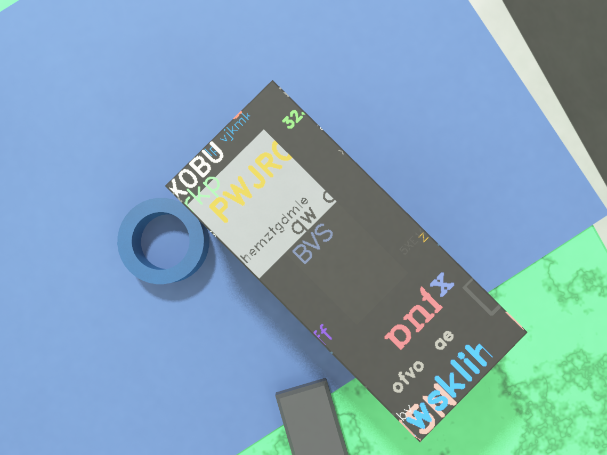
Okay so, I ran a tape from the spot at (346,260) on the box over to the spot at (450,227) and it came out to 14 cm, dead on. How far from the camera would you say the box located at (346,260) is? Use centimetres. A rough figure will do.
33 cm.
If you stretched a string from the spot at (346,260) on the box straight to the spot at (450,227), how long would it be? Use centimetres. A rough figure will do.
The answer is 14 cm.
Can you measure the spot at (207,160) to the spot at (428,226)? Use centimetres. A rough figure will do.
18 cm
